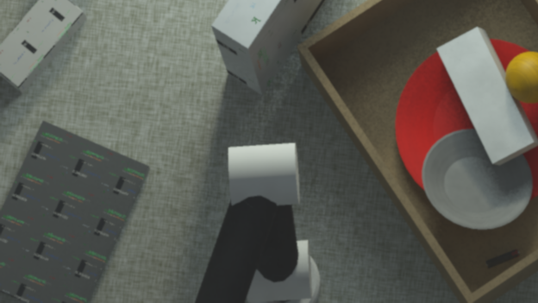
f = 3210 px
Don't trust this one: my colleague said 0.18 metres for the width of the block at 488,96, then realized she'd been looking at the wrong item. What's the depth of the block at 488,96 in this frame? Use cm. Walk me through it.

Physical size ≈ 6.0 cm
Edge pixels: (465, 107), (506, 87)
Apparent size = √((506 − 465)² + (107 − 87)²) = 46 px
Distance = focal length × physical size / apparent size = 3210 × 6.0 / 46 = 418.7 cm
